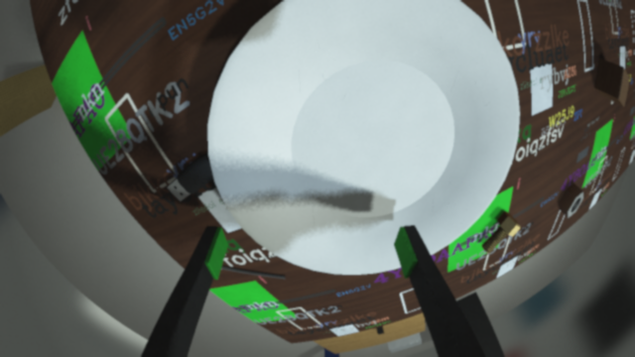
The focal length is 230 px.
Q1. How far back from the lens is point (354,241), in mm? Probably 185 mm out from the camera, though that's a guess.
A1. 134 mm

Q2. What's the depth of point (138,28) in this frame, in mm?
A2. 72 mm

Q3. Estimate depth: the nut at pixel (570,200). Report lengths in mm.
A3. 137 mm

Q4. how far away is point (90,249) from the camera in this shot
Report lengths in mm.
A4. 1252 mm

